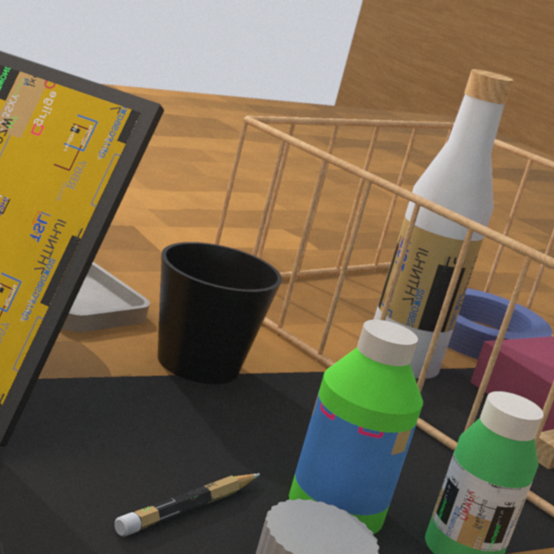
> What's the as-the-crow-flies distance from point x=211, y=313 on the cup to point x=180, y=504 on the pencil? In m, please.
Approx. 0.165 m
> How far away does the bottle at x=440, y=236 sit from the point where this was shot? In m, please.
Approx. 0.78 m
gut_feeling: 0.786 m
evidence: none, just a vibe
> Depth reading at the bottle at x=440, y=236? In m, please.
Approx. 0.78 m
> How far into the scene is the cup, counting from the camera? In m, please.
Approx. 0.708 m
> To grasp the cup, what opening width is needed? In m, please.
Approx. 0.071 m
